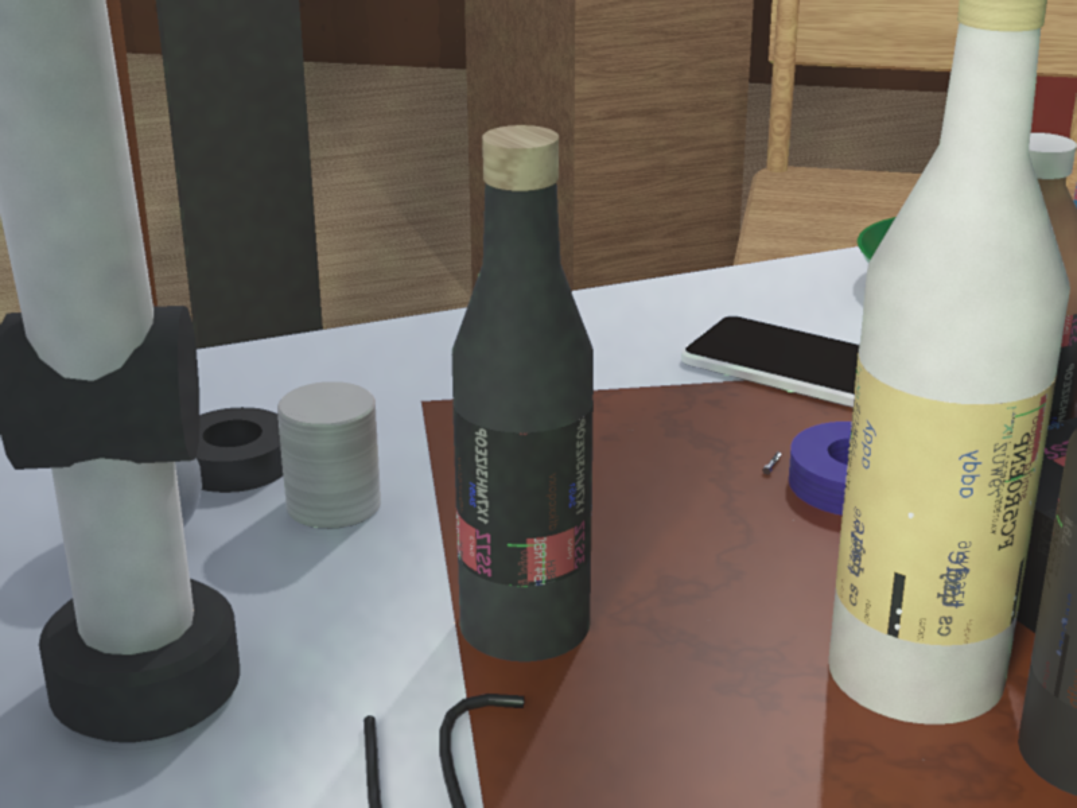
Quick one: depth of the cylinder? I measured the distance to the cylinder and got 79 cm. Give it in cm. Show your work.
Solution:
Distance = 79.0 cm (from the question)
There's nothing to calculate: the depth is 79.0 cm.
